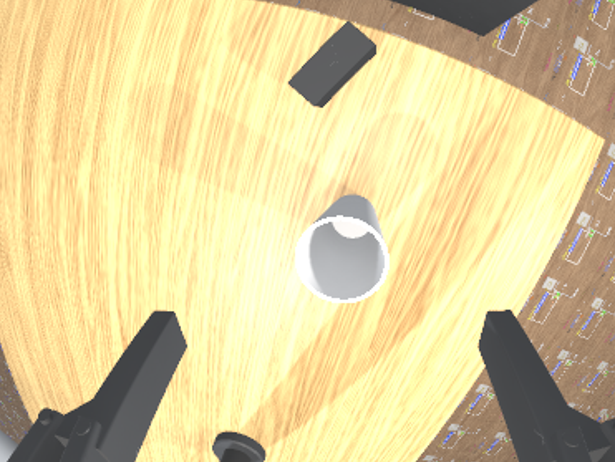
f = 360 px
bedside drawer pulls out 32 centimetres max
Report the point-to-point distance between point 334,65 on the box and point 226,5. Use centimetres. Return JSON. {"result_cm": 14.6}
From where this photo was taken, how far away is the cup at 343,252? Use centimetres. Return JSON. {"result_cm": 32.3}
